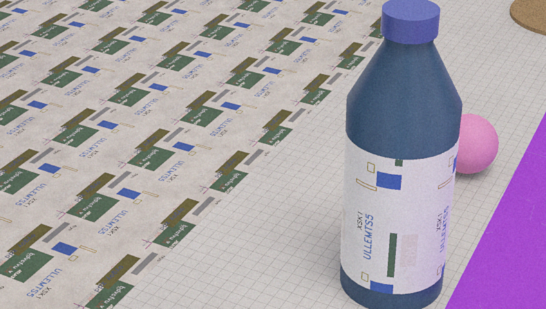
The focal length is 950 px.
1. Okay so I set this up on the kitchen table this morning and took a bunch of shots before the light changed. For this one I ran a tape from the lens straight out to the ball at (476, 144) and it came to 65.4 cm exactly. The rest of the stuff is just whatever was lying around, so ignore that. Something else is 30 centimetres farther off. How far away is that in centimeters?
95.4 centimetres
